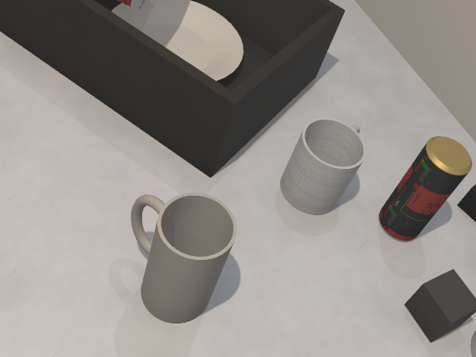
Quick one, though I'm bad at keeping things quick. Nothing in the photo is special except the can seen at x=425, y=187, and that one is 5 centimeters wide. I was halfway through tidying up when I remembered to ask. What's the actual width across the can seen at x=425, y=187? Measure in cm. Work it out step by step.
Real span ≈ 5.0 cm (as stated)
There's nothing to calculate: the width is 5.0 cm.
